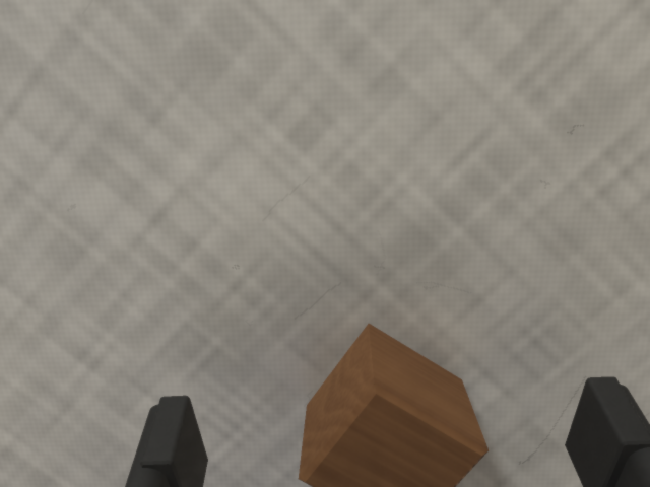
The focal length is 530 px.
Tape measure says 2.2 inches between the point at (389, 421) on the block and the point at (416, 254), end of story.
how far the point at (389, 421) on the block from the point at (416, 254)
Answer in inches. 2.2
